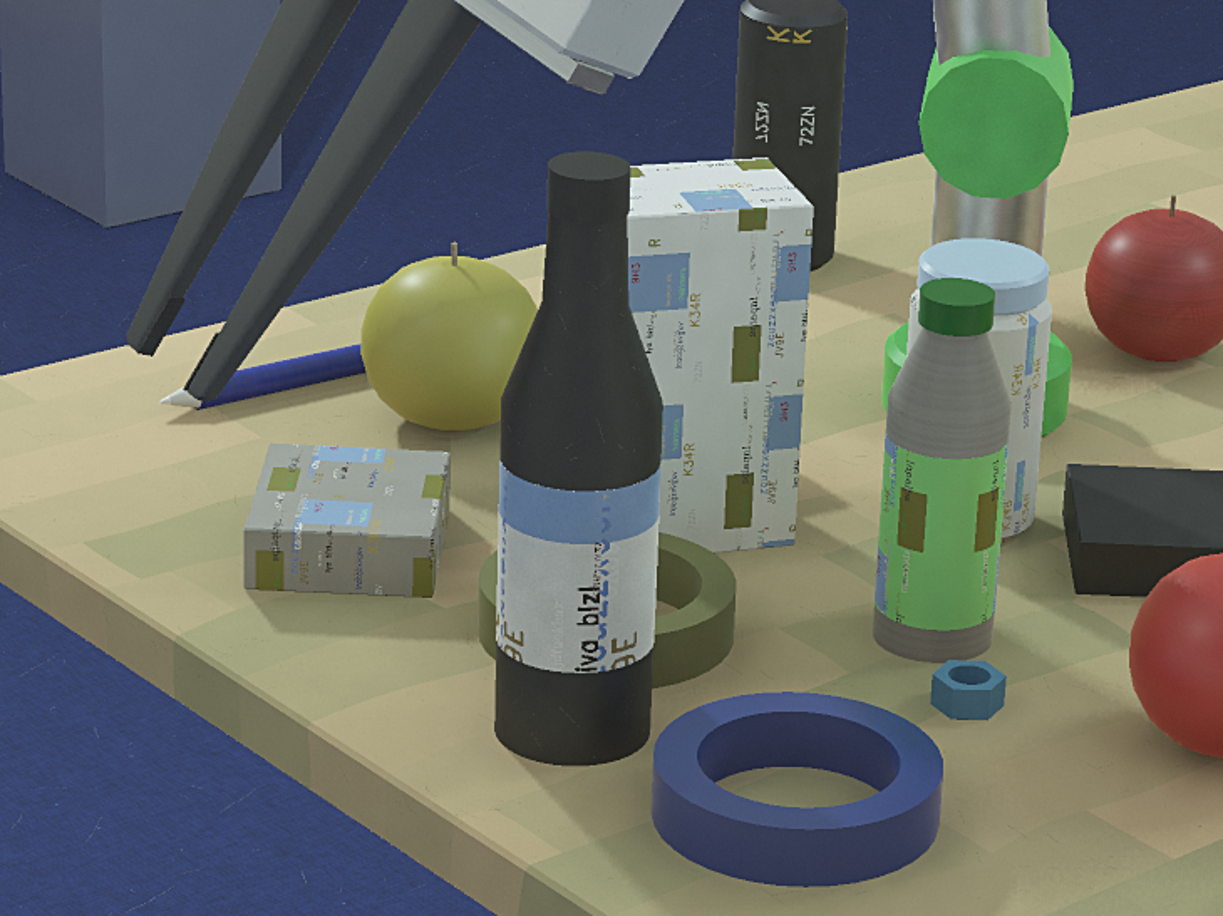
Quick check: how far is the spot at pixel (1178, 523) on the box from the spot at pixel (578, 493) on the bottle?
It's about 0.33 m.
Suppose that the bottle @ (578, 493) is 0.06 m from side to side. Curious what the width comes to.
From what you told me, 0.06 m.
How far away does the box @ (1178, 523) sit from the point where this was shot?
1.73 m.
